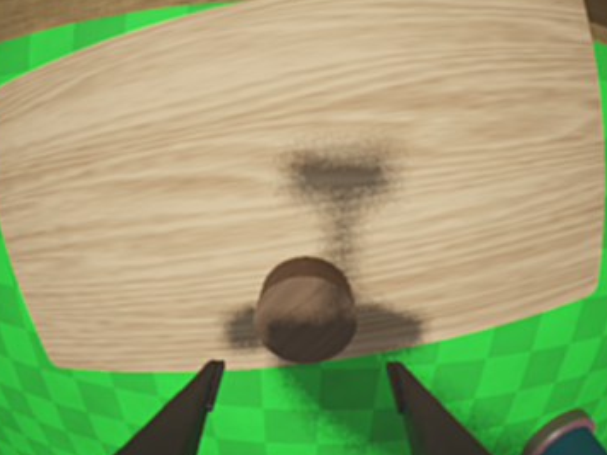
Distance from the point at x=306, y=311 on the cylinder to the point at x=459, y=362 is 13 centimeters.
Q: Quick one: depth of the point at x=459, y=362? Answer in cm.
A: 23.6 centimeters
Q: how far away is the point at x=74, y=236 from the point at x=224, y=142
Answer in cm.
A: 12.5 centimeters
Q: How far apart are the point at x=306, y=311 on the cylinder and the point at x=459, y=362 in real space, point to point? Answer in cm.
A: 13 centimeters
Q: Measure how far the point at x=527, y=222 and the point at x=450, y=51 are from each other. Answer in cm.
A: 11.7 centimeters
